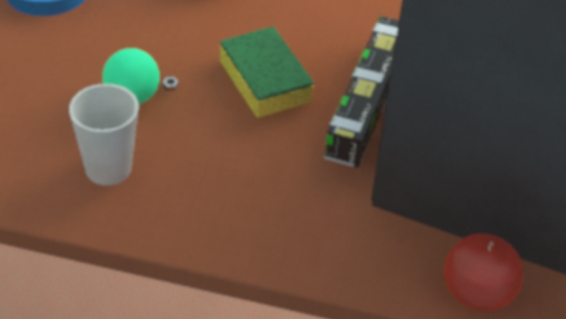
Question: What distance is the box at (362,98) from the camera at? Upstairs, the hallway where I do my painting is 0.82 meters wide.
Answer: 1.29 meters

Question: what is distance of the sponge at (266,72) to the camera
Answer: 1.35 meters

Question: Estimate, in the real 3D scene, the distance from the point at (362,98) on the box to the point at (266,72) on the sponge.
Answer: 0.12 meters

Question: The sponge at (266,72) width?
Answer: 0.08 meters

